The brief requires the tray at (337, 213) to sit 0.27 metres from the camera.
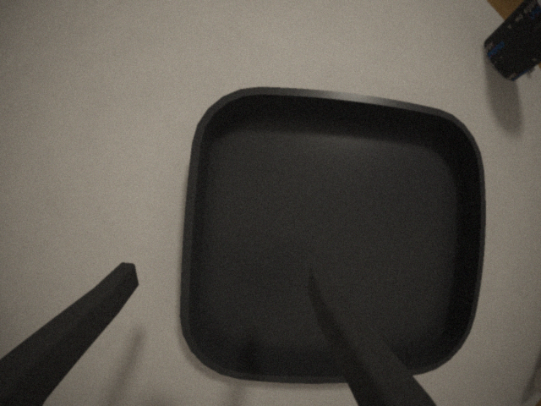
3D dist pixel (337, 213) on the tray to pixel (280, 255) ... 0.056 metres
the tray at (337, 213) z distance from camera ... 0.203 metres
